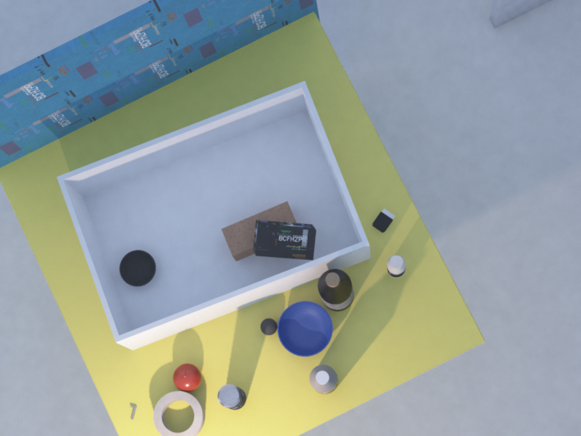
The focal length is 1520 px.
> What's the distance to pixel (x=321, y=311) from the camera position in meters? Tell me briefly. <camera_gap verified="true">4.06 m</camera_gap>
The depth of pixel (x=321, y=311) is 4.06 m.
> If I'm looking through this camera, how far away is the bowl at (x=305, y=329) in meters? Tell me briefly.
The z-distance from the camera to the bowl at (x=305, y=329) is 4.08 m.
